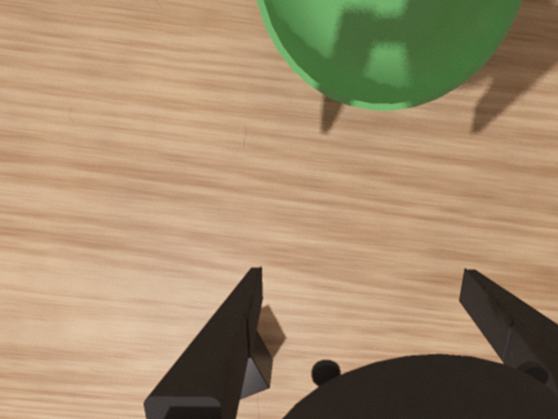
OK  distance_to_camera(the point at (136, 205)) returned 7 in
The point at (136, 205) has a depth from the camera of 7 in.
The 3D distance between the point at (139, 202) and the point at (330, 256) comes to 4 in.
